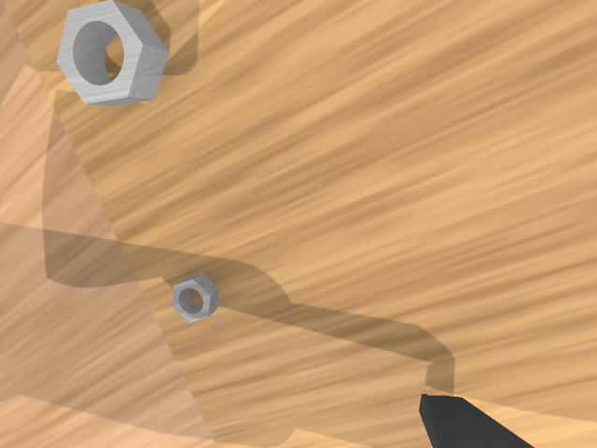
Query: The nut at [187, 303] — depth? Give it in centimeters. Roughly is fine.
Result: Roughly 11 centimeters.
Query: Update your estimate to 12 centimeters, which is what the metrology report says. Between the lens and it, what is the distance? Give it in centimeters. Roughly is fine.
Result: 12 centimeters.
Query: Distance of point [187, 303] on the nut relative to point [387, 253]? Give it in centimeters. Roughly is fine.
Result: Roughly 5 centimeters.
